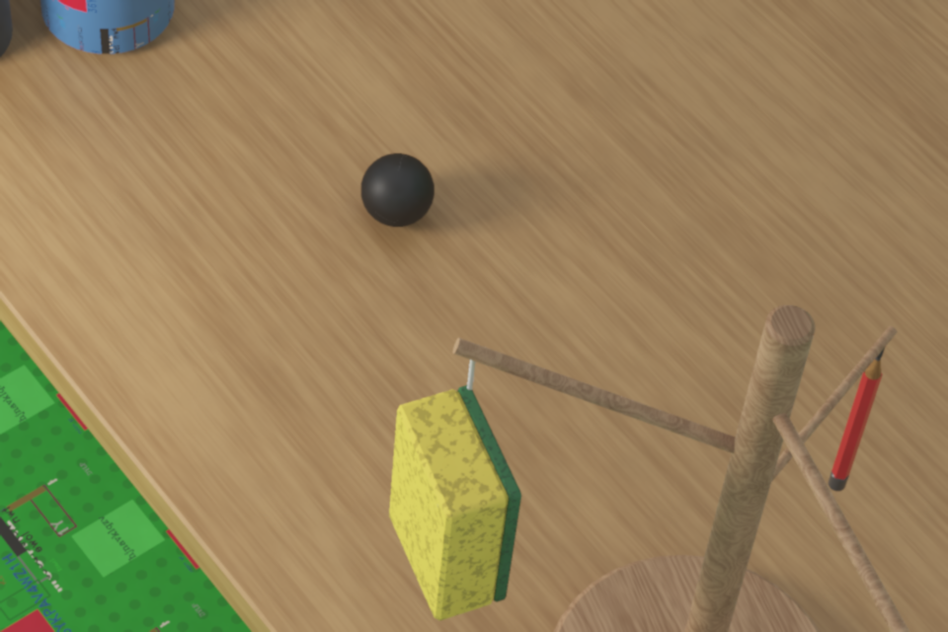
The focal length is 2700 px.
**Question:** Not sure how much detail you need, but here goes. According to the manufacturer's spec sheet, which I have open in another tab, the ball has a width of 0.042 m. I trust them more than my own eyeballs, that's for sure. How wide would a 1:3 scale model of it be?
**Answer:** 0.014 m

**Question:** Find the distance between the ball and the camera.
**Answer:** About 1.547 m

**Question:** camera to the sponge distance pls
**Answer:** About 1.182 m

